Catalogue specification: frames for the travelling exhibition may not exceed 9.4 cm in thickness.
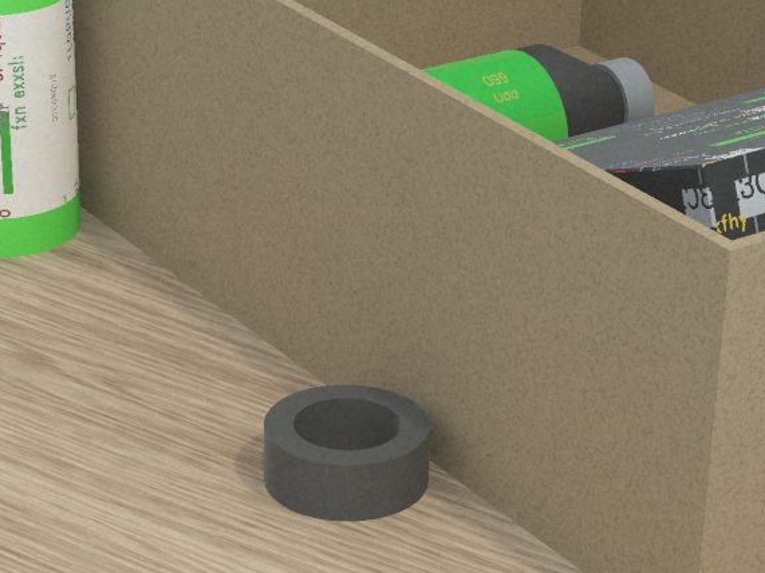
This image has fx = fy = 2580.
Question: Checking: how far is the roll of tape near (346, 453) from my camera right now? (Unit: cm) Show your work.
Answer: Physical size ~ 4.8 cm
Endpoints: (264, 453), (428, 453)
Size in the image = 428 - 264 = 164 px
Distance = focal length * physical size / size in the image = 2580 * 4.8 / 164 = 75.5 cm
